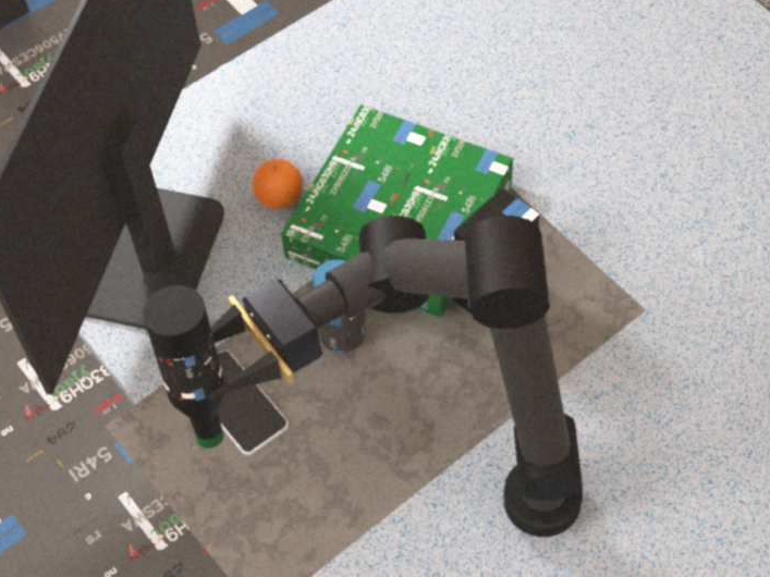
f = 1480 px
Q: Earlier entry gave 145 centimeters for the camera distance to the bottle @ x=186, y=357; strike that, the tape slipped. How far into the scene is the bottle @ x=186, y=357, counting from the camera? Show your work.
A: Real size ≈ 5.7 cm
Edge pixels: (161, 374), (218, 359)
Size in the image = √((218 − 161)² + (374 − 359)²) = 59 px
Distance from the camera = focal length × real size ÷ size in the image = 1480 × 5.7 ÷ 59 = 143.0 cm
